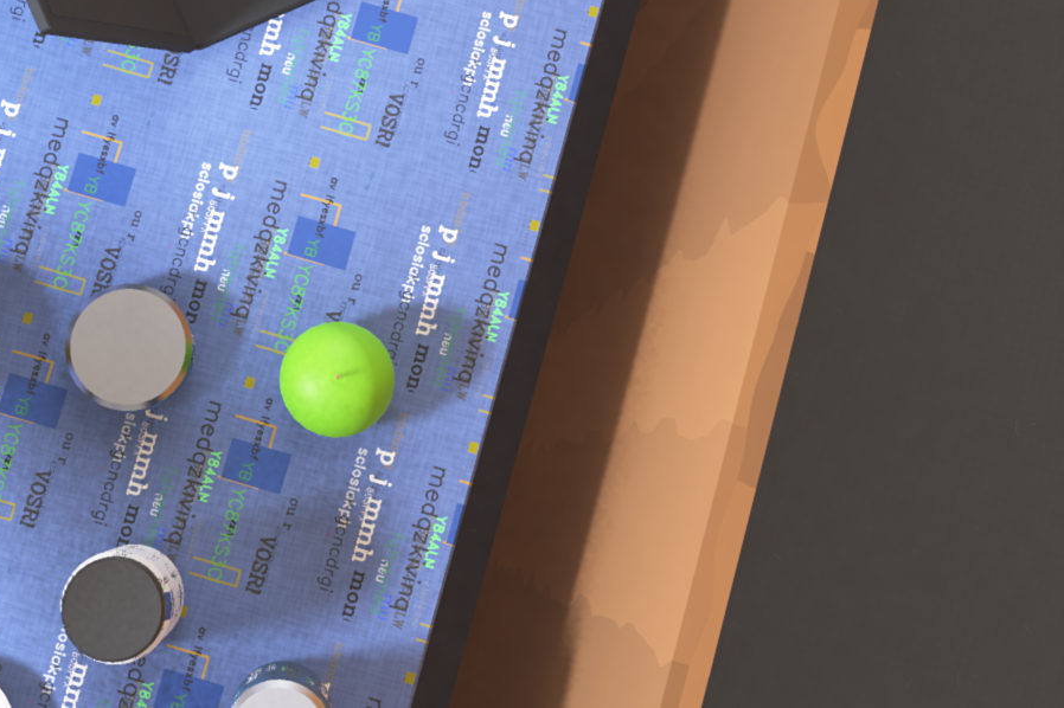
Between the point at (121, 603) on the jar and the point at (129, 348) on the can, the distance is 18.4 centimeters.
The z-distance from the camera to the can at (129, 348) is 125.4 centimeters.
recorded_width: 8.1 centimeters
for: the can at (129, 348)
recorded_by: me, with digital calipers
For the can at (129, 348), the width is 8.1 centimeters.
